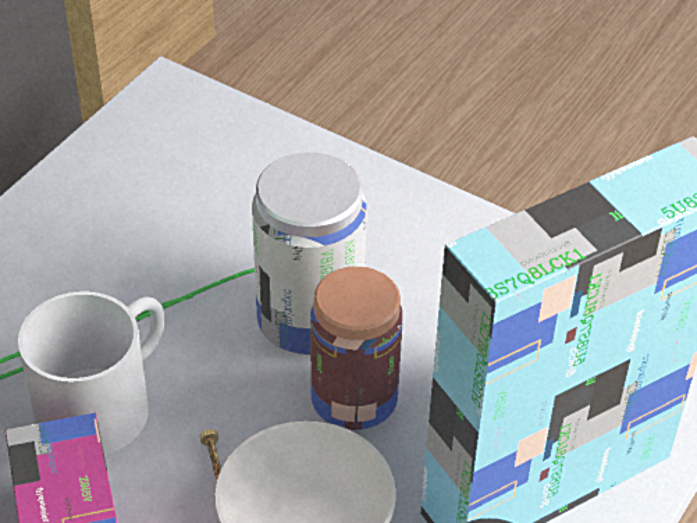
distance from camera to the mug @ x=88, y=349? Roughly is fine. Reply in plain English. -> The distance from the camera to the mug @ x=88, y=349 is 47in.
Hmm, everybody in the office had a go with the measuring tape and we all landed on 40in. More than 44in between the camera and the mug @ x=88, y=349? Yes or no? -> No
